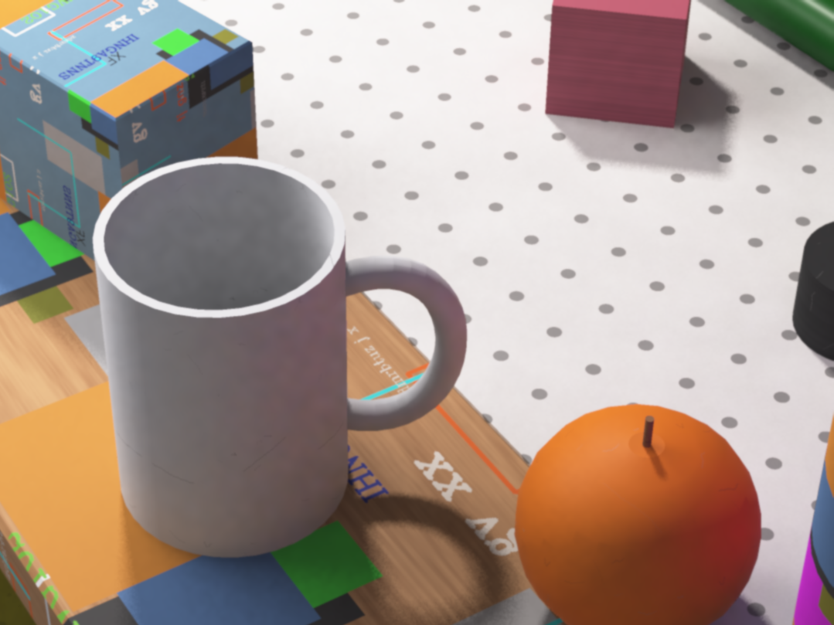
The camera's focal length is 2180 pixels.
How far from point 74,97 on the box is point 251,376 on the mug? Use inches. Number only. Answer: 6
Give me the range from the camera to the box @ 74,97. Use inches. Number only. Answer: 28.5
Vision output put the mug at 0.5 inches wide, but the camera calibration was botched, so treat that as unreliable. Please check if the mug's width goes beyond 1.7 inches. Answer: yes
